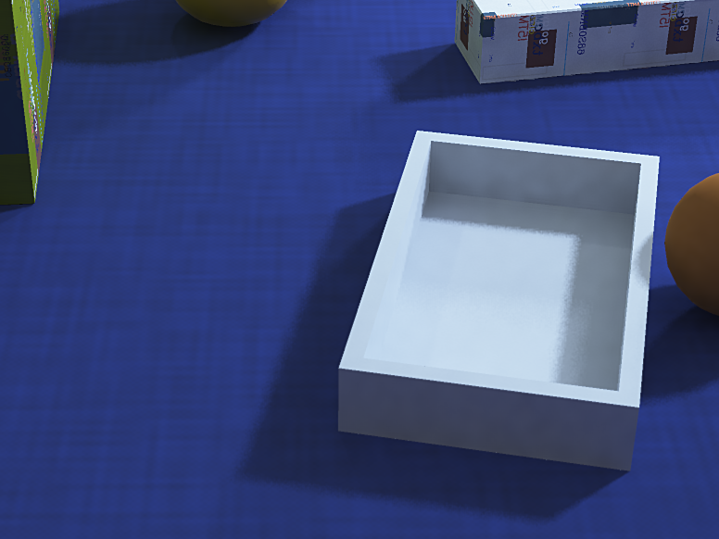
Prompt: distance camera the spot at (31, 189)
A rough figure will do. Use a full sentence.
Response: The distance between the lens and the spot at (31, 189) is 27 inches.

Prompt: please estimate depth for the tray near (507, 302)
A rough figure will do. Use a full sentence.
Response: Seen from the camera, the tray near (507, 302) lies at a depth of 25 inches.

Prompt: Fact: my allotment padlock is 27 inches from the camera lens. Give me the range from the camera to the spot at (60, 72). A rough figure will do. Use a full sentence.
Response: The spot at (60, 72) is at a depth of 31 inches.

